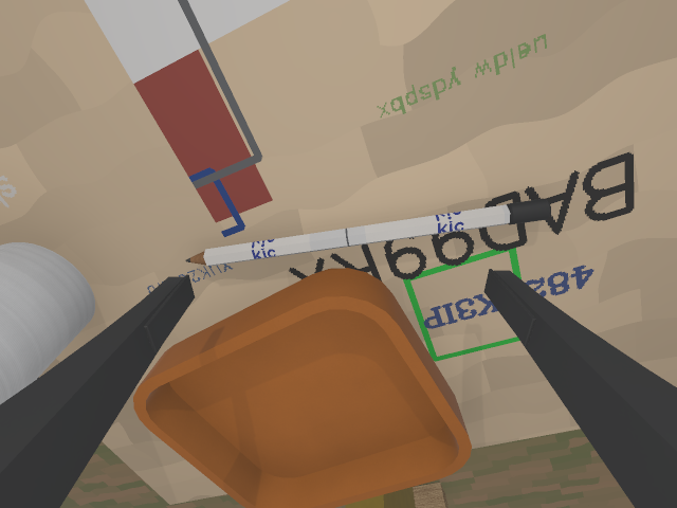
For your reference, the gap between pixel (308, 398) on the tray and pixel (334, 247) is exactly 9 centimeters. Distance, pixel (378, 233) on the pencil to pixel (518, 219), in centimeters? Approx. 5 centimetres
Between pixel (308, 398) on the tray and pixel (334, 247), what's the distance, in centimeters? 9 centimetres
